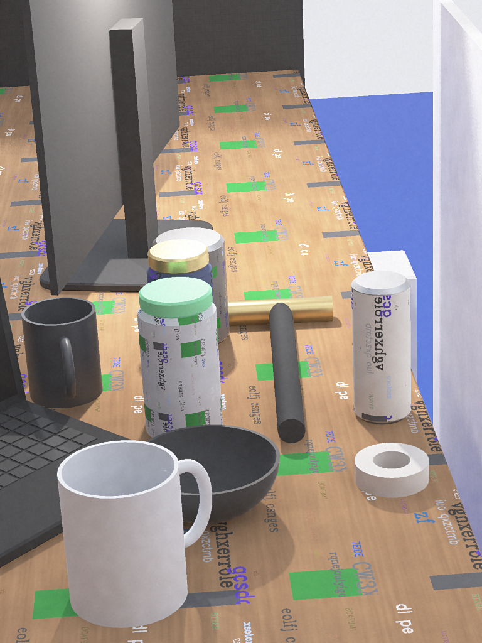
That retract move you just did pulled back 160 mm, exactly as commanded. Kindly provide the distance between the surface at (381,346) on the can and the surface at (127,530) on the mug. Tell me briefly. About 372 mm apart.
